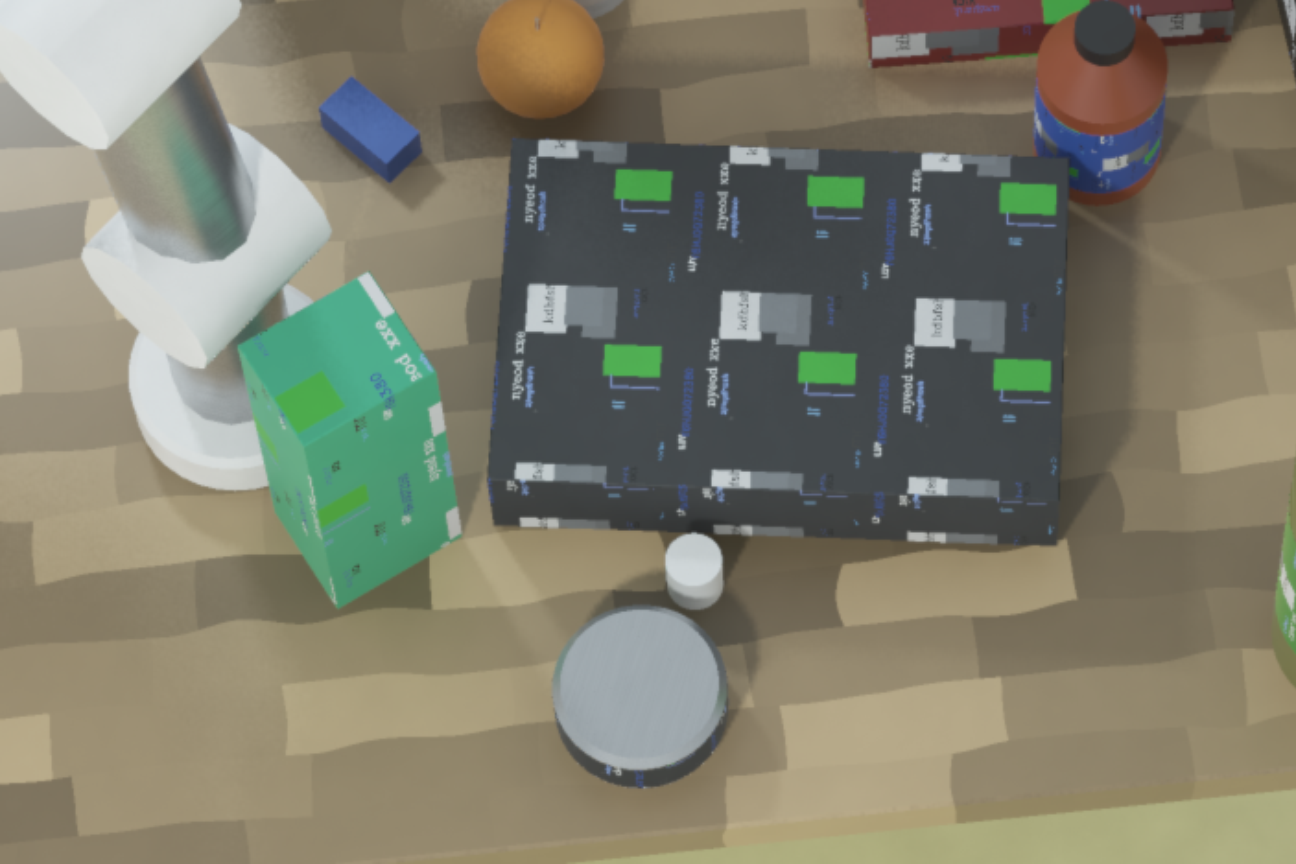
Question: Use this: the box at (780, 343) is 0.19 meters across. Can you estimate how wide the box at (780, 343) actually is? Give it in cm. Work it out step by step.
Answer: Actual span = 19.0 cm (your figure)
There's nothing to calculate: the width is 19.0 cm.
